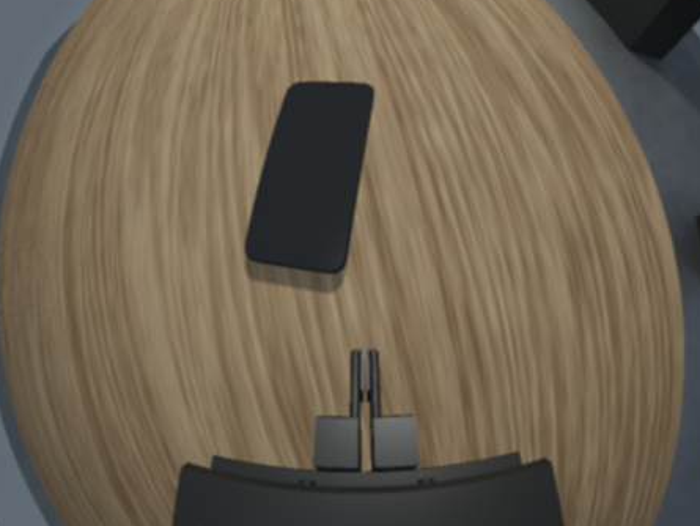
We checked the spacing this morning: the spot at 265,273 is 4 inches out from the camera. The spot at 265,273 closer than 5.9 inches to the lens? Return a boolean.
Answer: True
